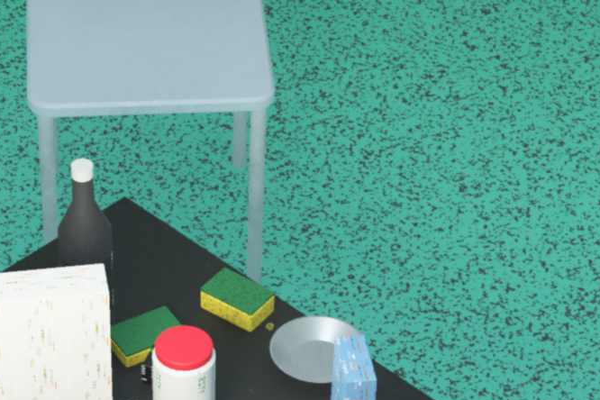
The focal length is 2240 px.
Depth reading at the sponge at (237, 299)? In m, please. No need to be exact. It's 3.3 meters away.
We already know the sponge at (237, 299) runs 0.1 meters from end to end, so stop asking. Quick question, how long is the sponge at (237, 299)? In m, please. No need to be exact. According to the information above, 0.1 meters.
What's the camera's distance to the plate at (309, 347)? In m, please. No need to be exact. Depth: 3.2 meters.
